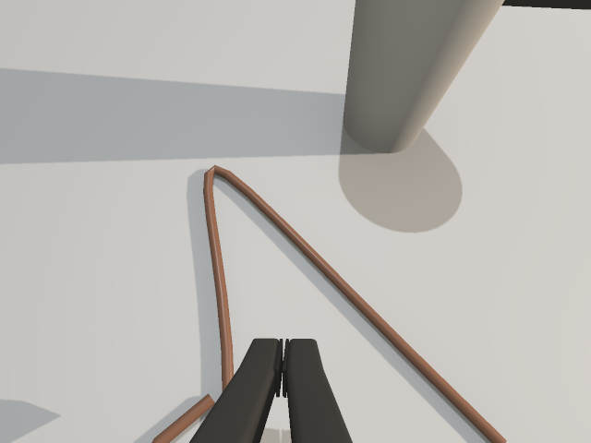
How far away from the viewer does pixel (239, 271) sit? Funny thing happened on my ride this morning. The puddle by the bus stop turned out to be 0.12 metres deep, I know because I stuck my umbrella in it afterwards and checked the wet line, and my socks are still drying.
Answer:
approximately 0.217 metres
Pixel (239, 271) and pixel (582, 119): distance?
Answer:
approximately 0.253 metres
